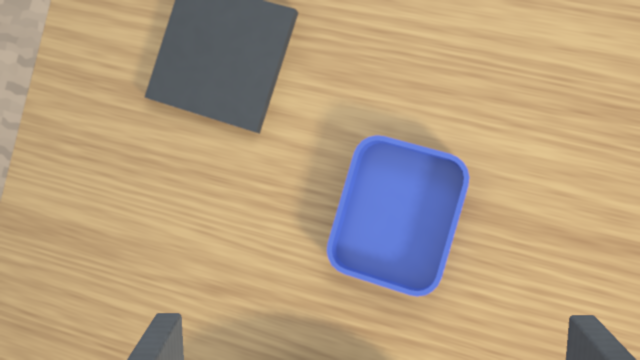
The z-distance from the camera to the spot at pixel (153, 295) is 50.2cm.
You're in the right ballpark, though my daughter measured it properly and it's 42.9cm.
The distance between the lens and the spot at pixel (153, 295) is 42.9cm.
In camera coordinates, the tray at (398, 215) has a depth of 39.4cm.
